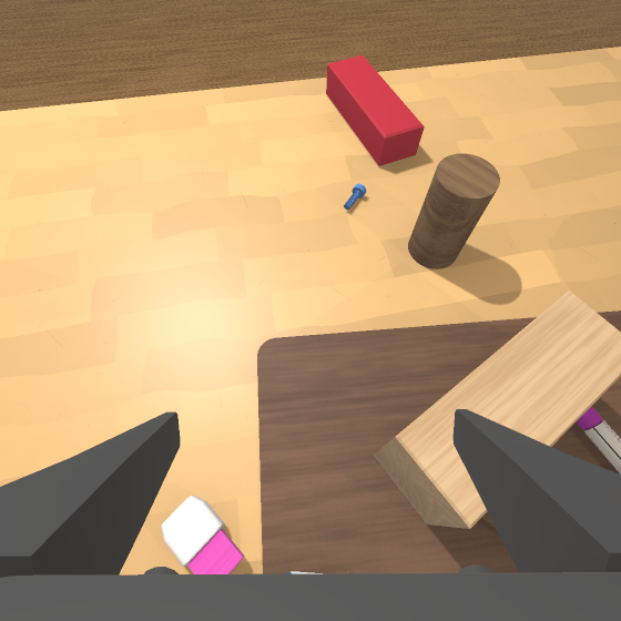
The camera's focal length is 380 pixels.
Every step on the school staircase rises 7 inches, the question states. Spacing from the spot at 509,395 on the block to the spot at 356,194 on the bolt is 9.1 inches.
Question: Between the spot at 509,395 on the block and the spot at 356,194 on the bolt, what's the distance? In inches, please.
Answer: 9.1 inches

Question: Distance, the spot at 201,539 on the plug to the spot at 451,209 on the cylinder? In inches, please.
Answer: ~10.6 inches

